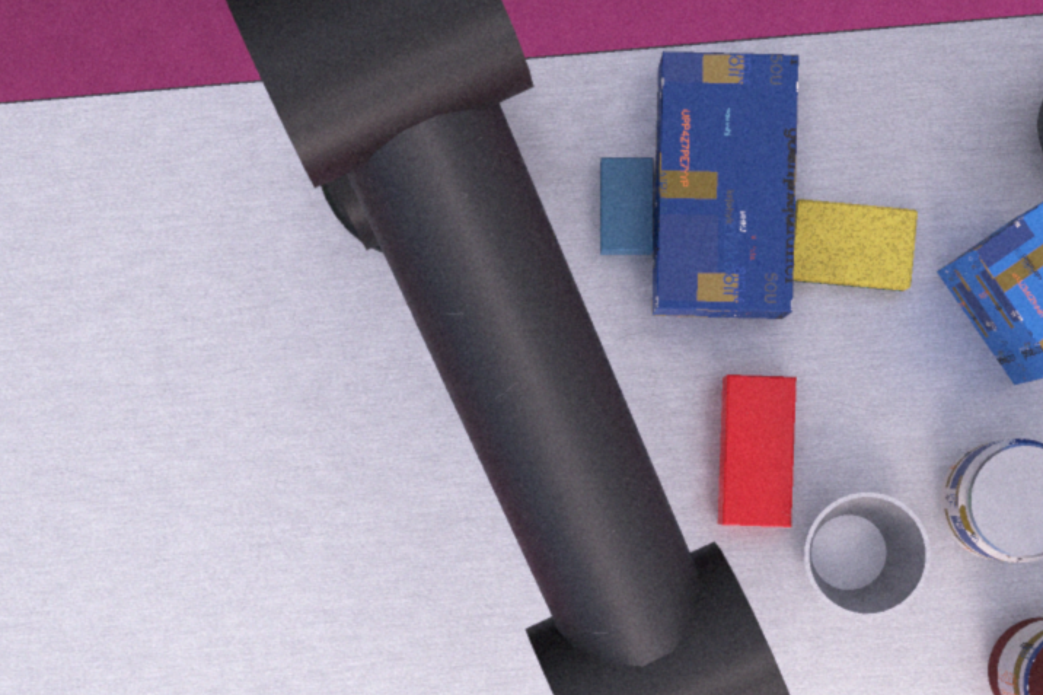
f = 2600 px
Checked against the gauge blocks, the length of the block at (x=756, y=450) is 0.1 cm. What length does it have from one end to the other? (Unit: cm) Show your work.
0.1 cm can't be right, so I'll go by the picture.
Distance from the camera ~ 178.5 cm
Edges: (754, 524), (759, 376)
Size in pixels = sqrt((759 - 754)**2 + (524 - 376)**2) = 148 px
Real size = distance from the camera * size in pixels / focal length = 178.5 * 148 / 2600 = 10.2 cm
